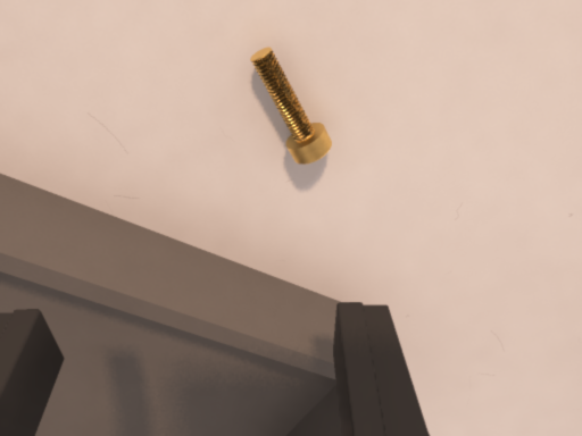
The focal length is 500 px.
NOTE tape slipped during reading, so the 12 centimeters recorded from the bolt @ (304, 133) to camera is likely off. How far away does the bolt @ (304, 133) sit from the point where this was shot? Roughly 12.9 centimeters.
